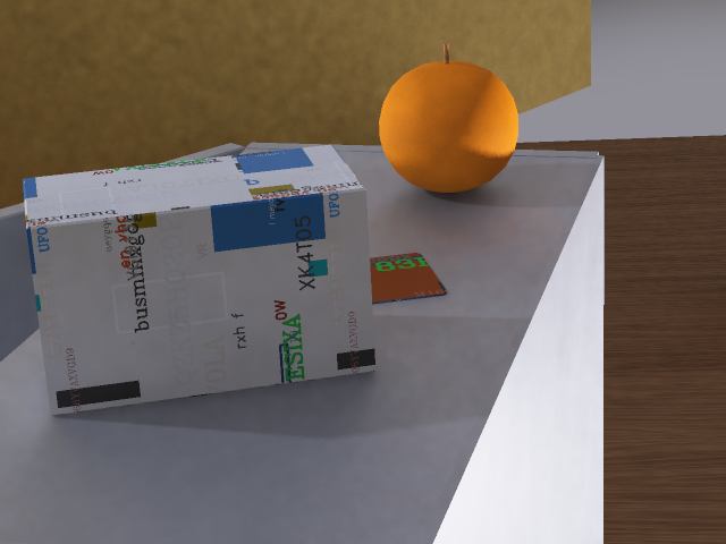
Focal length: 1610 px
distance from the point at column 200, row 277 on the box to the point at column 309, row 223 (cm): 4
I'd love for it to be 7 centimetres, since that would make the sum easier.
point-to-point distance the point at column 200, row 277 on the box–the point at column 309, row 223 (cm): 4
